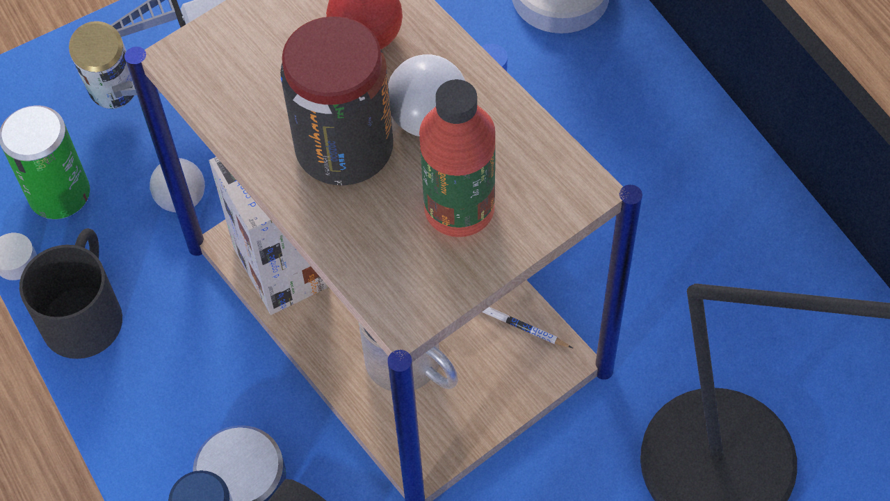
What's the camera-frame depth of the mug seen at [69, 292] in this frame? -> 160.6 centimeters
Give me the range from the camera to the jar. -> 117 centimeters
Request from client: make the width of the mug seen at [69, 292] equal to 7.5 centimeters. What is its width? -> 8 centimeters
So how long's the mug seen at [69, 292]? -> 11.4 centimeters
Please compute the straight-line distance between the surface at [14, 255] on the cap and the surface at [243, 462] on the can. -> 34.4 centimeters
